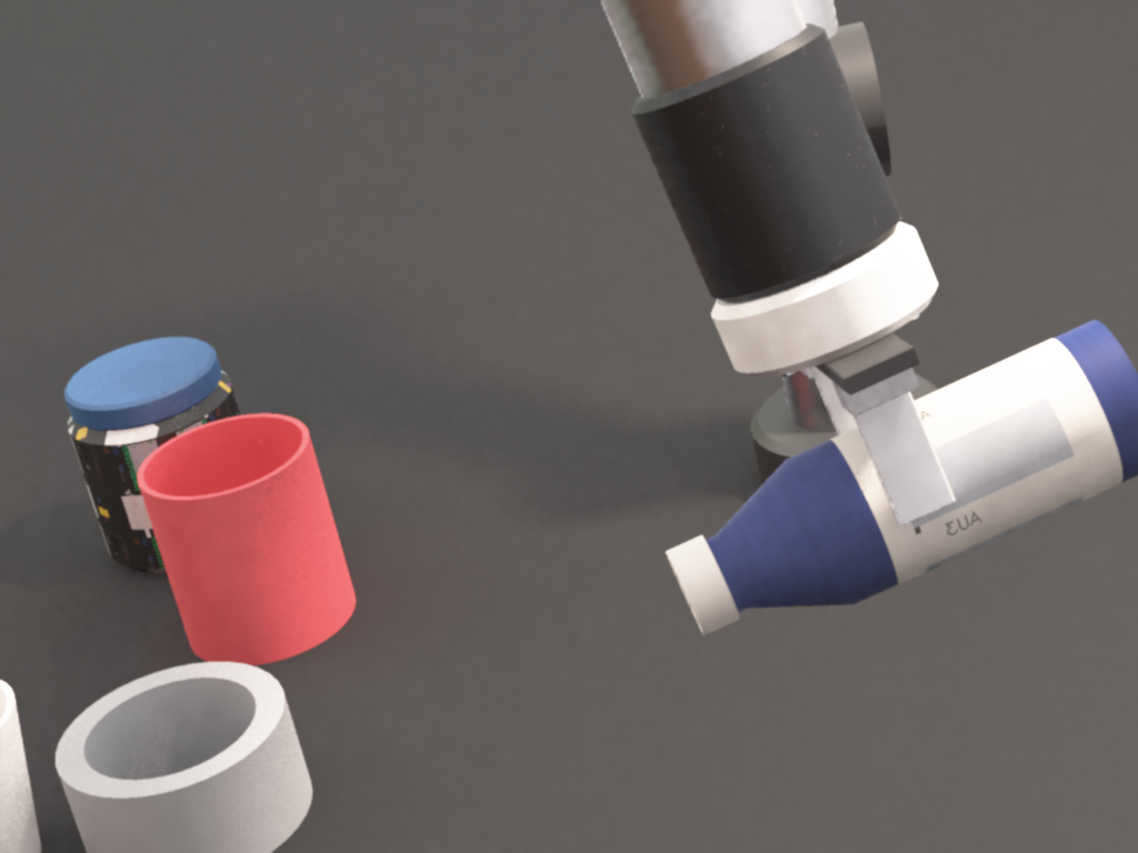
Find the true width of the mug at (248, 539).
around 8 centimeters
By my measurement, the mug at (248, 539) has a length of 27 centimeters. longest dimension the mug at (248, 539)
27 centimeters
